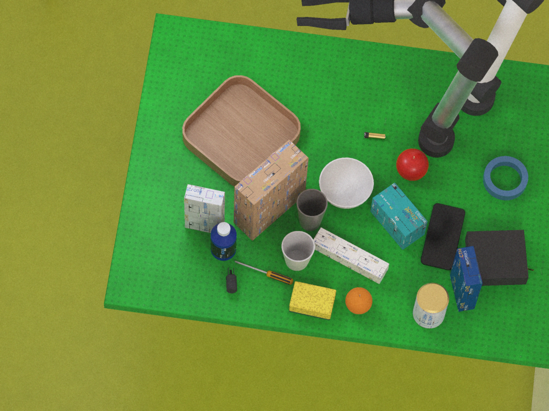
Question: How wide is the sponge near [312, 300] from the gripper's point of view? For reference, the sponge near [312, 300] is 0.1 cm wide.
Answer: I think there's been a mix-up: it looks like 0.1 m, not 0.1 cm.

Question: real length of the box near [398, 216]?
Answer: 0.14 m.

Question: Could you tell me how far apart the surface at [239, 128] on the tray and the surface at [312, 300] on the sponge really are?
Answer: 0.49 m.

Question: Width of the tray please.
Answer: 0.24 m.

